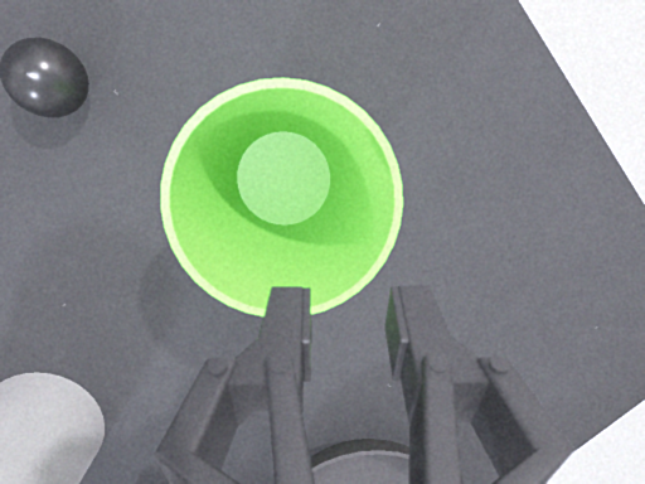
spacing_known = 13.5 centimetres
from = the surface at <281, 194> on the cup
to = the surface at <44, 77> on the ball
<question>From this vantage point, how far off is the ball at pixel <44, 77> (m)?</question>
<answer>0.209 m.</answer>
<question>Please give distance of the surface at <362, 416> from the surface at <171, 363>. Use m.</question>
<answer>Straight line: 0.142 m.</answer>
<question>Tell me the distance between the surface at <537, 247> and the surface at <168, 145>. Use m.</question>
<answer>Straight line: 0.253 m.</answer>
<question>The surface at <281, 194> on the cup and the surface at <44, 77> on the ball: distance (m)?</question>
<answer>From what you told me, 0.135 m.</answer>
